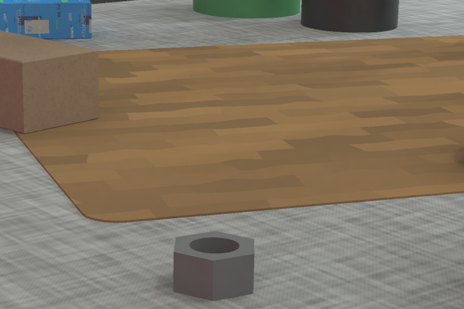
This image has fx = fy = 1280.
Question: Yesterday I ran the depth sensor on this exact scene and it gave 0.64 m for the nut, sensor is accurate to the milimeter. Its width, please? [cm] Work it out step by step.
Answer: Distance = 64.0 cm (as stated)
Edges: (173, 265), (253, 266)
Apparent size = √((253 - 173)² + (266 - 265)²) = 80 px
Actual size = distance · apparent size / focal length = 64.0 · 80 / 1280 = 4.0 cm
